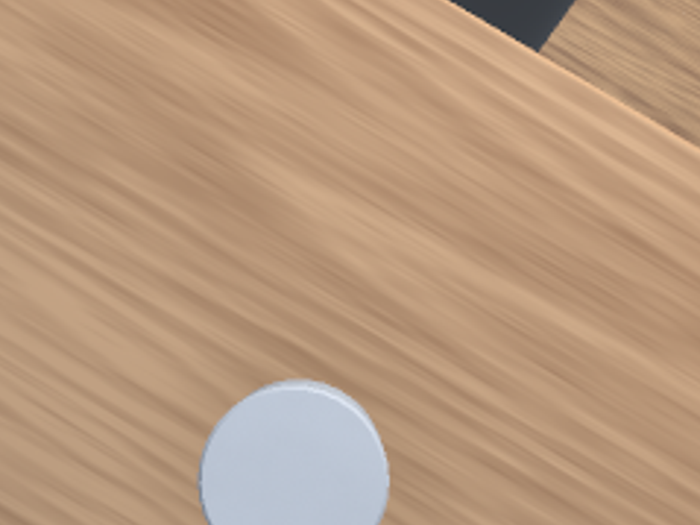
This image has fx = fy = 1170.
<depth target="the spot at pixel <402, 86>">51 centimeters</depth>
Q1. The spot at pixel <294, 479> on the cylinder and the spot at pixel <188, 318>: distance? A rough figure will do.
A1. About 9 centimeters.

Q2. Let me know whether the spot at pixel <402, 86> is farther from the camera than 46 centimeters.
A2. Yes.

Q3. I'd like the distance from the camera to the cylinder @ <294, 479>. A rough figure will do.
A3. About 45 centimeters.

